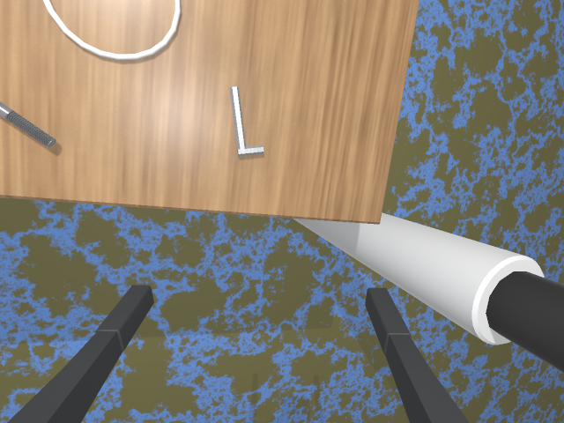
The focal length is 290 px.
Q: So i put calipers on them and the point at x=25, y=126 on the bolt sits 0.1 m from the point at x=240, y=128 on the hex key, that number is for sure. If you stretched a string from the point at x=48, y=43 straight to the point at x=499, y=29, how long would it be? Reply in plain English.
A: Straight-line distance, the point at x=48, y=43 to the point at x=499, y=29: 1.19 m.
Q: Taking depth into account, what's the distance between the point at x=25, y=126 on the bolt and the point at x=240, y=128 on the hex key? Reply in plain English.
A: Taking depth into account, the point at x=25, y=126 on the bolt and the point at x=240, y=128 on the hex key are 0.1 m apart.
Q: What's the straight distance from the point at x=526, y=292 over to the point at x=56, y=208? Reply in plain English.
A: The point at x=526, y=292 and the point at x=56, y=208 are 0.81 m apart.
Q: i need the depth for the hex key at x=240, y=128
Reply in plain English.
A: The hex key at x=240, y=128 is at a depth of 0.16 m.
